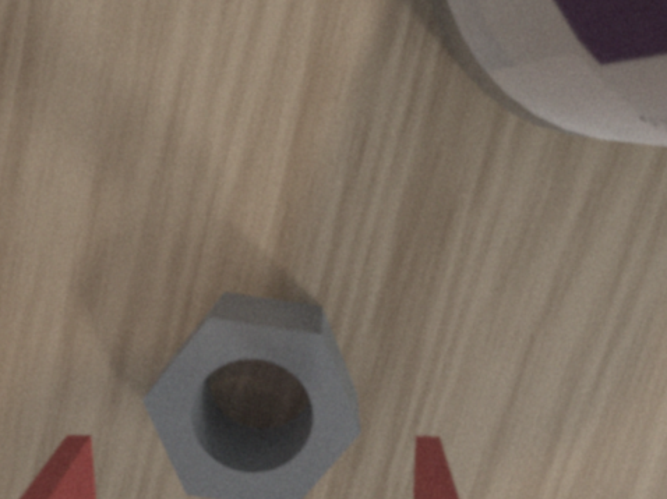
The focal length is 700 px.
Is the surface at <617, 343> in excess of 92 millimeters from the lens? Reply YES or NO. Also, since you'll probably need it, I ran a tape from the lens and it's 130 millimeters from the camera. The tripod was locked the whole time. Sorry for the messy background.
YES

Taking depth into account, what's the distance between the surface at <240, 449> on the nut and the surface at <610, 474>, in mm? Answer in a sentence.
The 3D distance between the surface at <240, 449> on the nut and the surface at <610, 474> comes to 71 millimeters.

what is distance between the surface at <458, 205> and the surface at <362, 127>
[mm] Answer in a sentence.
Going straight from the surface at <458, 205> to the surface at <362, 127> covers 22 millimeters.

